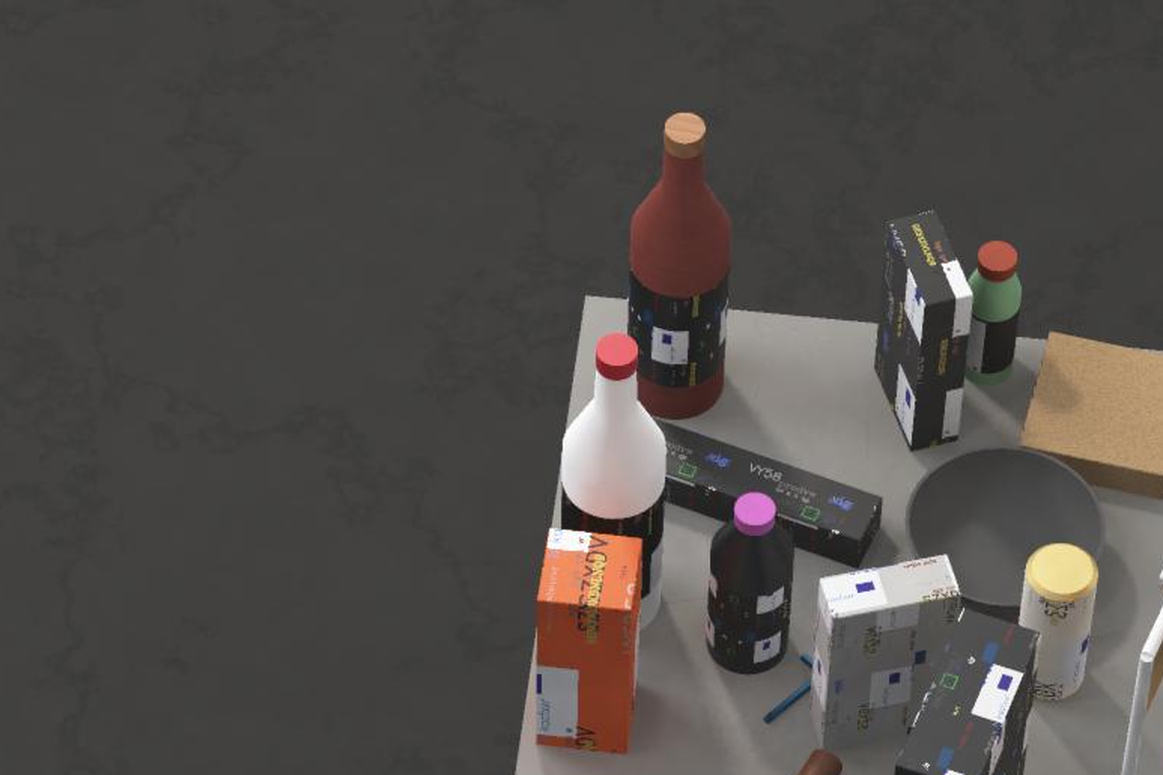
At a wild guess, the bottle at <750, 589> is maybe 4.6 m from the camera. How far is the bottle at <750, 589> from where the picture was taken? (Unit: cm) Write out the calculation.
True size ≈ 6.2 cm
Opposite edges: (708, 580), (792, 585)
Size in pixels = √((792 - 708)² + (585 - 580)²) = 84 px
Focal length ≈ 5590 px
Depth = focal length · true size / size in pixels = 5590 · 6.2 / 84 = 412.6 cm
